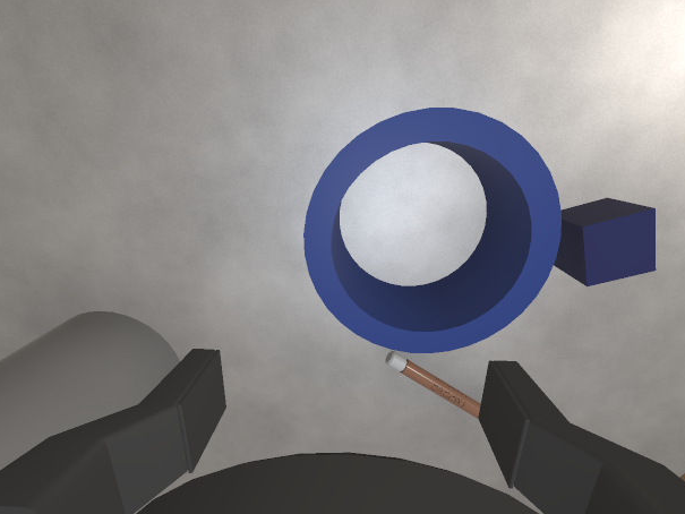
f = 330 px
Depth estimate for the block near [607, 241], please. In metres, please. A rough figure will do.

Roughly 0.14 m

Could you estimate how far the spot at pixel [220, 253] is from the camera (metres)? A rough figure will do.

Roughly 0.18 m

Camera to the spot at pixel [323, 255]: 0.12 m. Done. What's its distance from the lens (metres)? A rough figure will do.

0.12 m

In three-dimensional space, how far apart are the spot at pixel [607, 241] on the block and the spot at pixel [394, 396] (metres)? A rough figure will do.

Roughly 0.13 m

